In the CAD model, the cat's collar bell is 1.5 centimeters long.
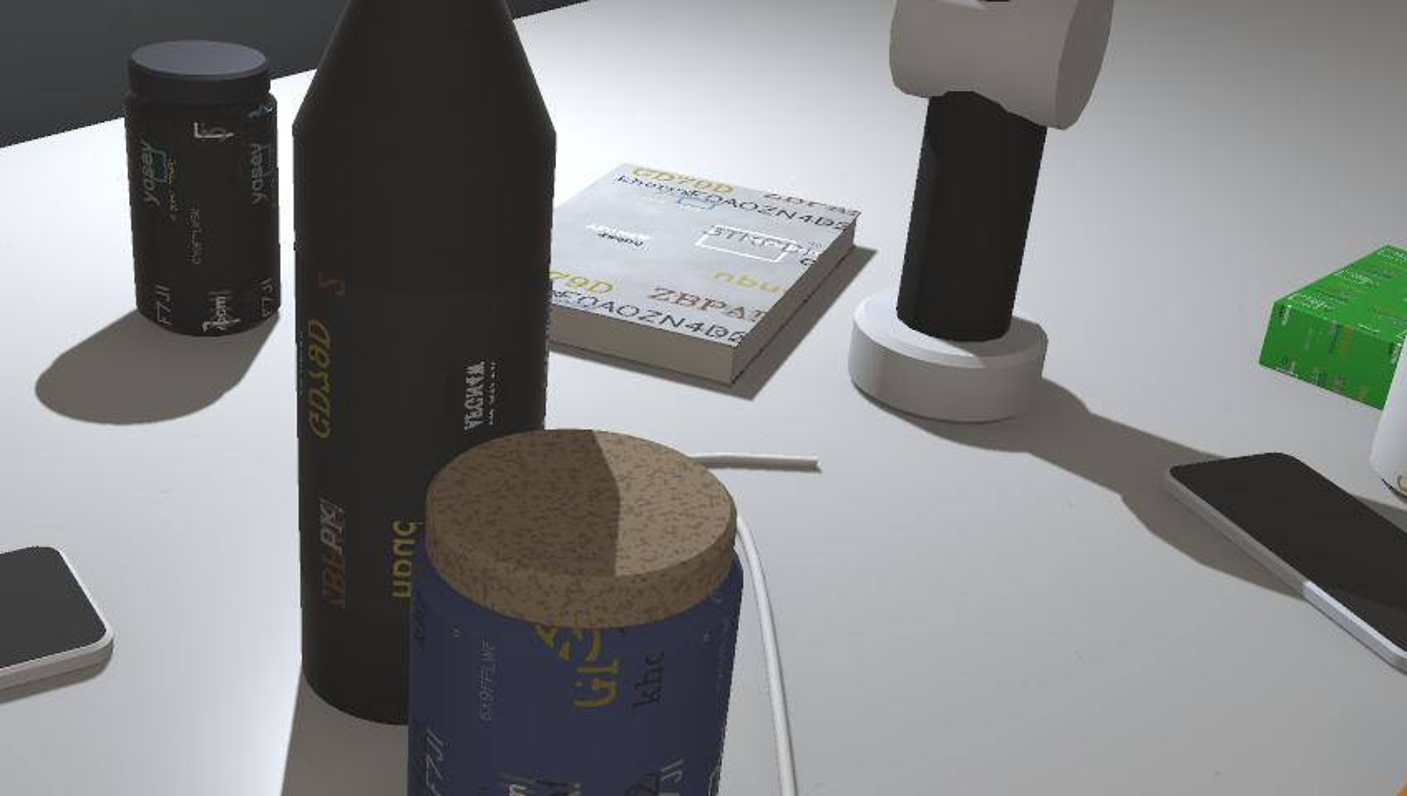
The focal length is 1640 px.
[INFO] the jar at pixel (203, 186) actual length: 13.5 centimeters
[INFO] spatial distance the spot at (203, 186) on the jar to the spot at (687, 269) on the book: 24.4 centimeters
